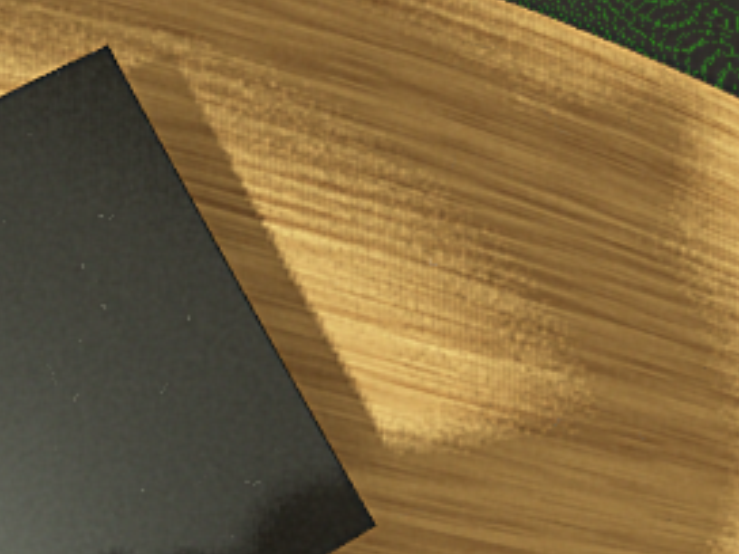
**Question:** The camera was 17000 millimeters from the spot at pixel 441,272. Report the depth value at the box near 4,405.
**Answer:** ~170 millimeters

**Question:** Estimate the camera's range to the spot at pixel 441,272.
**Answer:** About 232 millimeters, going by the photo. Is 17000 millimeters a typo?

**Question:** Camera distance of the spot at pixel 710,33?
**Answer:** ~1344 millimeters

